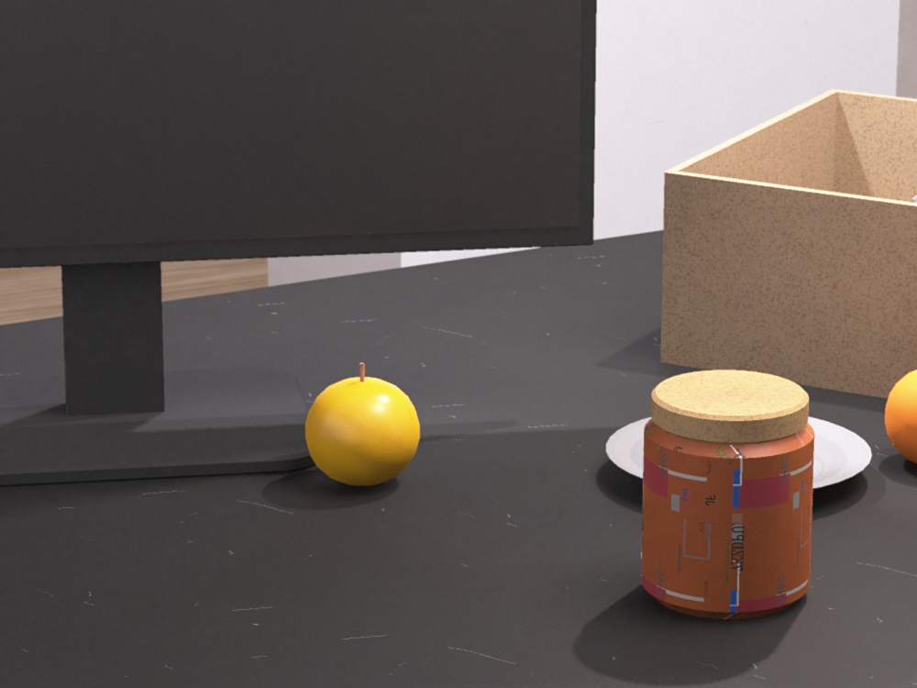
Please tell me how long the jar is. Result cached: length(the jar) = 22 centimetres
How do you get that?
Physical size = 22.0 cm (your figure)
Answer: 22.0 cm
